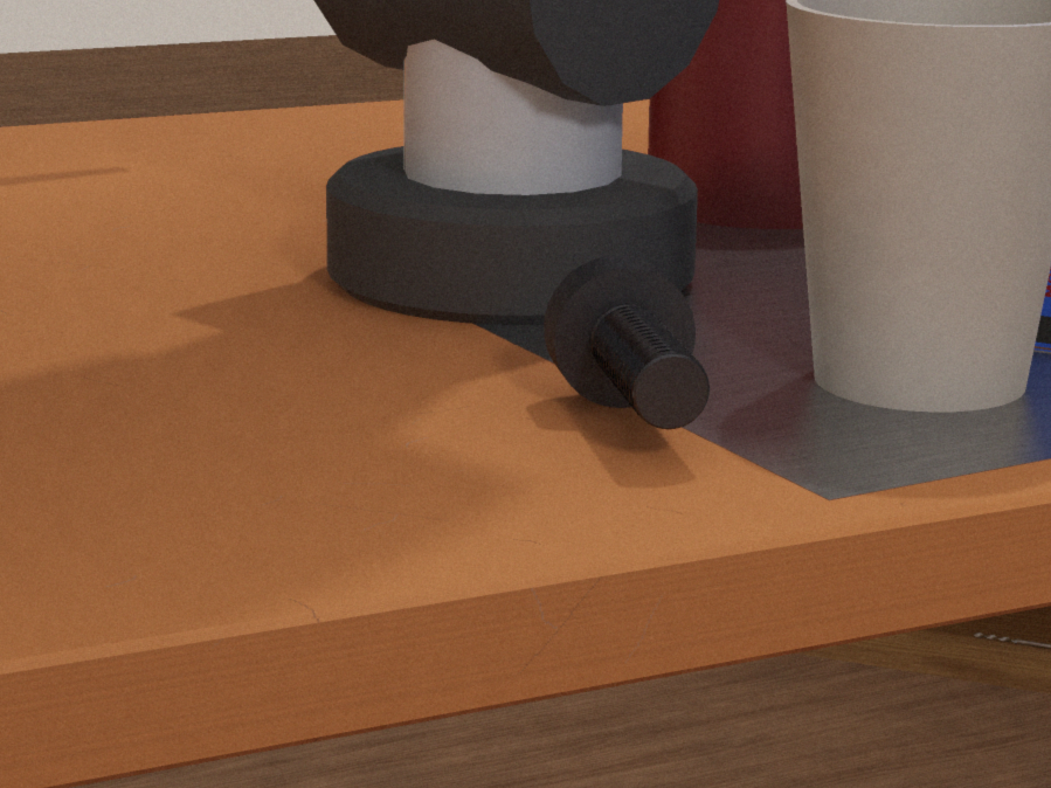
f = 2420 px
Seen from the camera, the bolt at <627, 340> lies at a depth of 60.7 cm.
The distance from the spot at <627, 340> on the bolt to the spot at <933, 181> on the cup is 8.9 cm.
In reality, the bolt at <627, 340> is 3.7 cm wide.
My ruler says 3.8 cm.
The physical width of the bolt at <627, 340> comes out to 3.8 cm.
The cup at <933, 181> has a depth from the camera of 63.7 cm.
